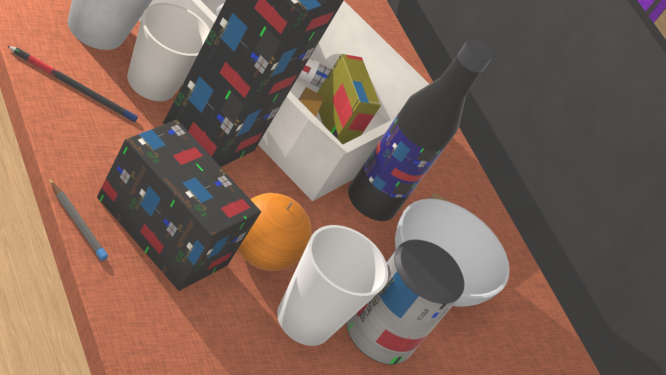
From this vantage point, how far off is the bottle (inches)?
Approx. 49.7 in.

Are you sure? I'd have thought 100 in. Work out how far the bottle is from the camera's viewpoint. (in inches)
Approx. 49.7 in.

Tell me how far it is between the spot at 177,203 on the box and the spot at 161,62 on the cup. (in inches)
Approx. 8.2 in.

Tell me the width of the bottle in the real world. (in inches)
Approx. 2.3 in.

